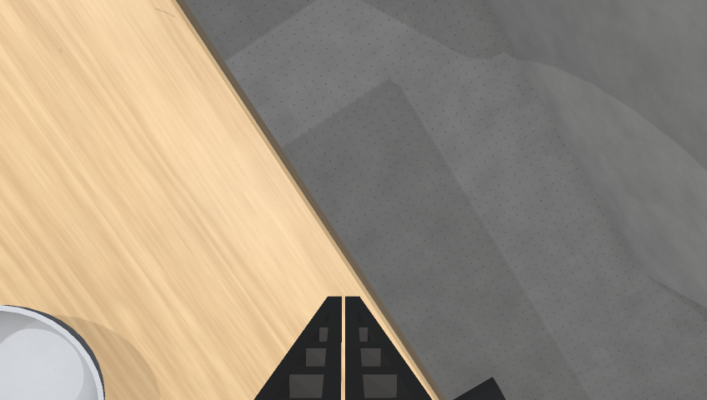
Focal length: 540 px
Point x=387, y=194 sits 919 millimetres from the camera.
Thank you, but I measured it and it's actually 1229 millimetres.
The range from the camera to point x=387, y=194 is 1229 millimetres.
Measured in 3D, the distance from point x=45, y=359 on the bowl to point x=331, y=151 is 854 millimetres.
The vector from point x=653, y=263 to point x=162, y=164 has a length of 1086 millimetres.
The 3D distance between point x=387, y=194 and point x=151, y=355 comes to 855 millimetres.
